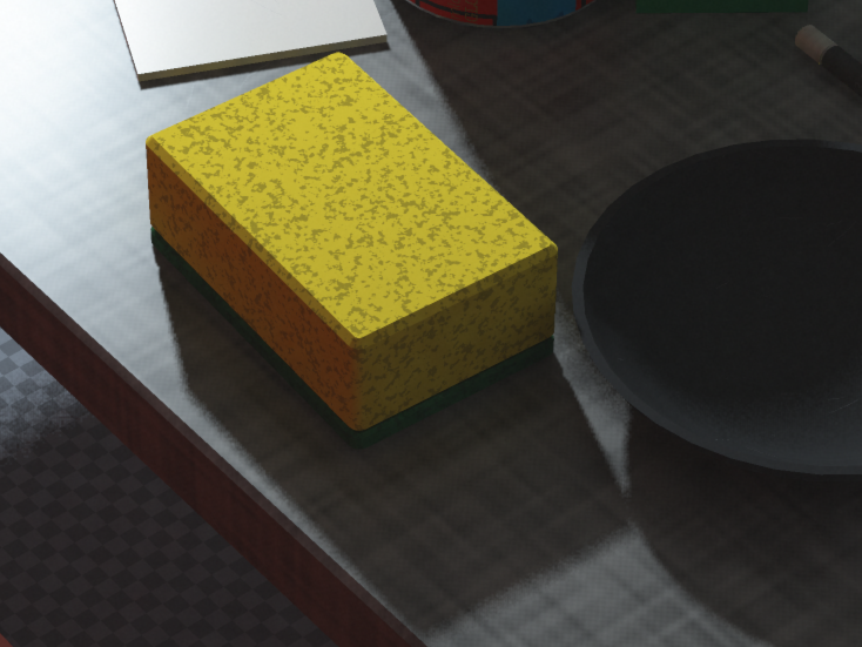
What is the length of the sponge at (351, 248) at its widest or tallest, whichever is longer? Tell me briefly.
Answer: 108 mm.
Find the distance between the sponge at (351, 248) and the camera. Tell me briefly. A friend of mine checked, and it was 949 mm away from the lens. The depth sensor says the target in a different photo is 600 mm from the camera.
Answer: It's 949 mm away.
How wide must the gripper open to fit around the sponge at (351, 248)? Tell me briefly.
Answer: 75 mm
